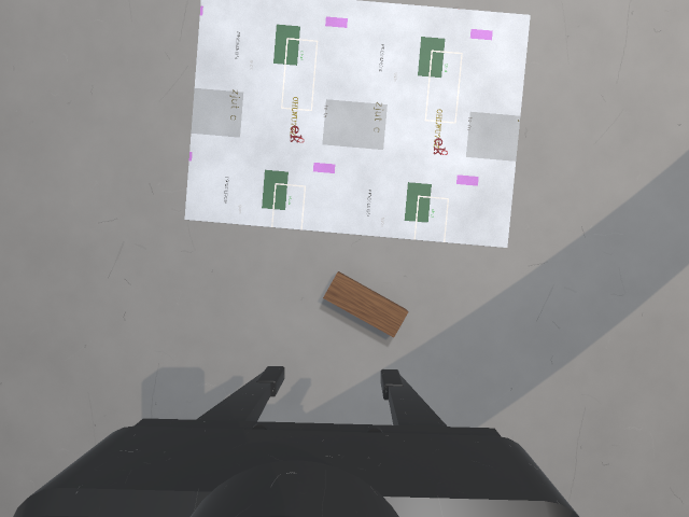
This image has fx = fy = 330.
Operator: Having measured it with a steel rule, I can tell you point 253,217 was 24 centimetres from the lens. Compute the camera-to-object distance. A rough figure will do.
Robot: 24 centimetres
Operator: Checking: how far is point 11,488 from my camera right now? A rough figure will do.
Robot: 25 centimetres
